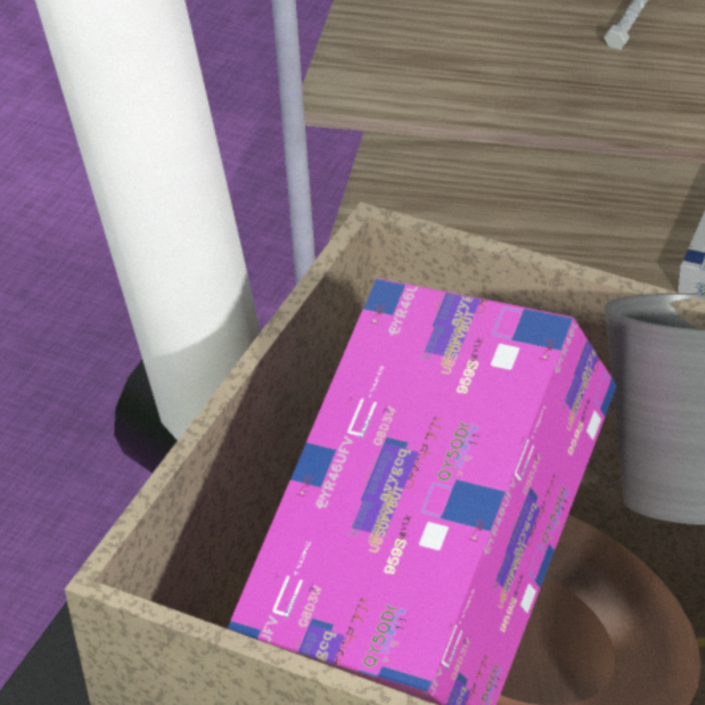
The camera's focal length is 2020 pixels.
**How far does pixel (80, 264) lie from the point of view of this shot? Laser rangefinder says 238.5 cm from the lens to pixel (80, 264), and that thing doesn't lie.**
238.5 cm

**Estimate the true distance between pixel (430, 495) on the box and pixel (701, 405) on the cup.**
12.7 cm

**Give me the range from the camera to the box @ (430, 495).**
78.2 cm

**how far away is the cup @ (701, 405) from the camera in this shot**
82.8 cm

